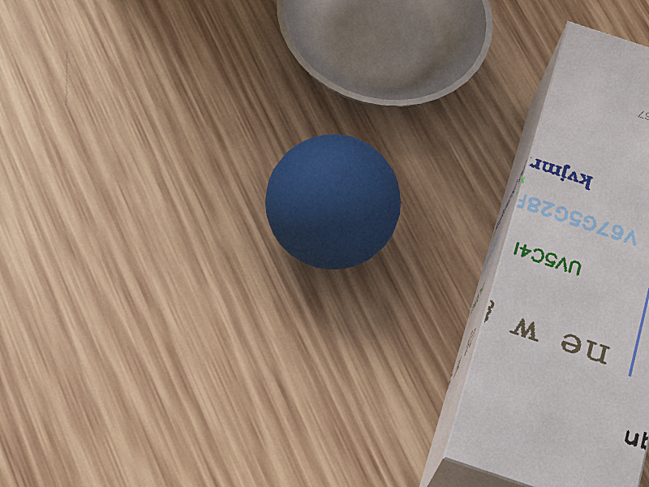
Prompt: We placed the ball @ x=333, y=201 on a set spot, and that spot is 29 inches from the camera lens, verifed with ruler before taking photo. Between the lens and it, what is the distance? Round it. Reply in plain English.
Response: The ball @ x=333, y=201 sits 29 inches from the camera.

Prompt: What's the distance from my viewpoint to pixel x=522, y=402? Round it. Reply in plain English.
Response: The distance between the lens and pixel x=522, y=402 is 27 inches.

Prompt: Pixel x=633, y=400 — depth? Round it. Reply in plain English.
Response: Seen from the camera, pixel x=633, y=400 lies at a depth of 27 inches.

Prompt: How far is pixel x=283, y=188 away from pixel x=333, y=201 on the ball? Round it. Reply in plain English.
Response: Pixel x=333, y=201 on the ball and pixel x=283, y=188 are 1 inch apart.

